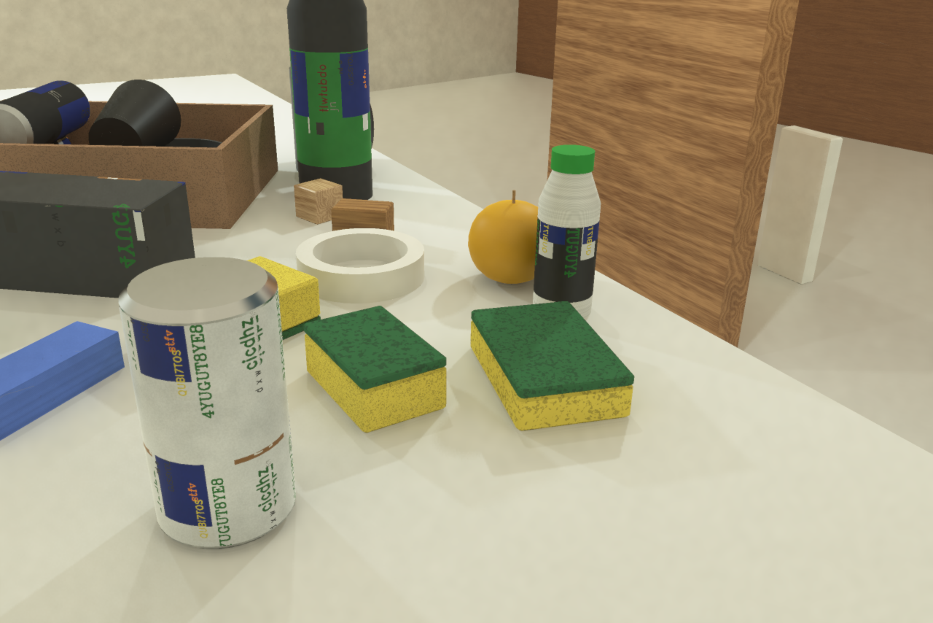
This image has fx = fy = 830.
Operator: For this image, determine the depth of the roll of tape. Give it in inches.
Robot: 24.5 inches
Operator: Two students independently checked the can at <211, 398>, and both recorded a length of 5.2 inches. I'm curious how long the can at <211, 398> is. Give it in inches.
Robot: 5.2 inches
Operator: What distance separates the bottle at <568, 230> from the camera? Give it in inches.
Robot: 22.8 inches
